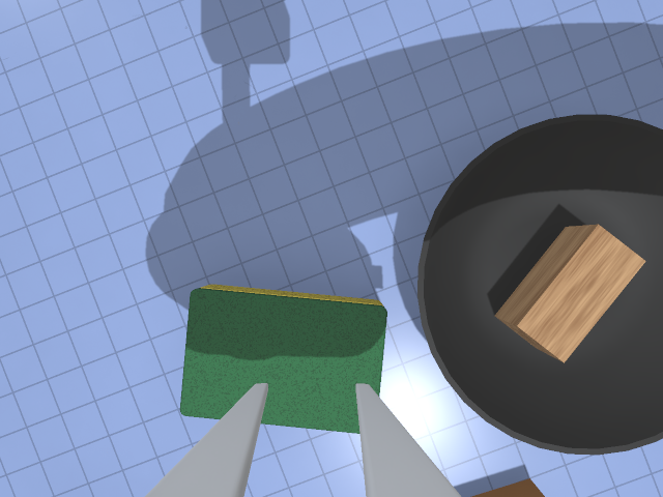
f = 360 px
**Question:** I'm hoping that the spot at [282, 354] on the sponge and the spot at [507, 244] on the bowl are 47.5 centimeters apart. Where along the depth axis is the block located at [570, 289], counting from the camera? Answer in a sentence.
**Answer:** The depth is 17.7 centimeters.

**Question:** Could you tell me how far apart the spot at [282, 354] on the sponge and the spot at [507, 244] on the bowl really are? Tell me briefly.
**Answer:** Looks like 13.8 centimeters.

